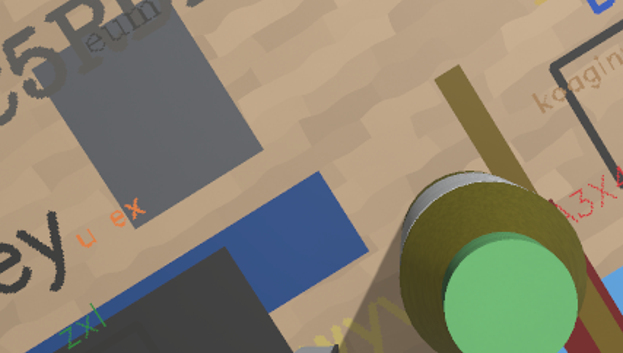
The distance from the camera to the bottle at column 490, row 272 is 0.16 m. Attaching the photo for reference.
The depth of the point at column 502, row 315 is 0.16 m.
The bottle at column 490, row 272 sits 0.16 m from the camera.
